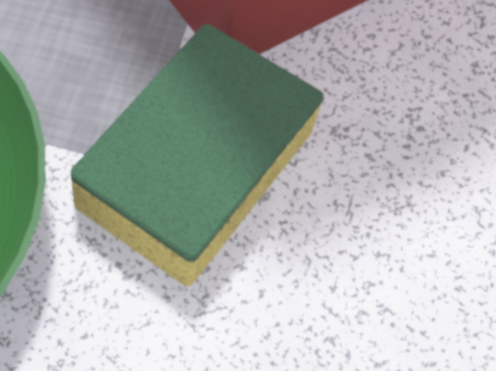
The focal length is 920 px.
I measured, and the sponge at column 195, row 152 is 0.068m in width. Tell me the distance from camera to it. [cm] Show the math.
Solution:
Real span = 6.8 cm, as given
Edge pixels: (134, 100), (259, 197)
Span in pixels = √((259 − 134)² + (197 − 100)²) = 158 px
Depth = focal length × real span ÷ span in pixels = 920 × 6.8 ÷ 158 = 39.6 cm
